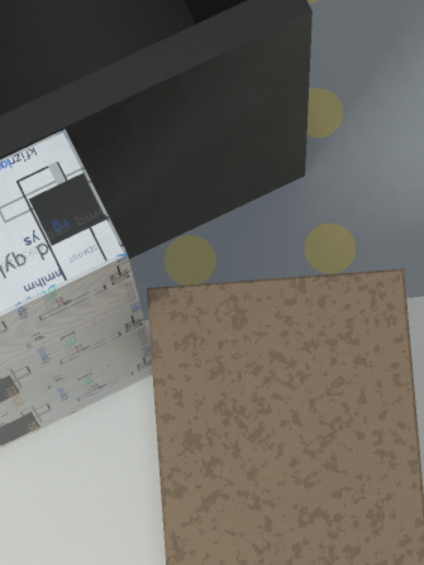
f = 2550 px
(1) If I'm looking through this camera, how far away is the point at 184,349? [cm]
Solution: 72.4 cm
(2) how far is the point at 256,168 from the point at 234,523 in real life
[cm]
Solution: 13.2 cm
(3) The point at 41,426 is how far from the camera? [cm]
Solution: 81.3 cm
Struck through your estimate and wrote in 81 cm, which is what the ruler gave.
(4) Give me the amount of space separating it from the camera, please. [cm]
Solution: 81 cm
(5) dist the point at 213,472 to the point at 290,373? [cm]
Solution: 3.5 cm
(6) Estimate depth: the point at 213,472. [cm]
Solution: 71.4 cm
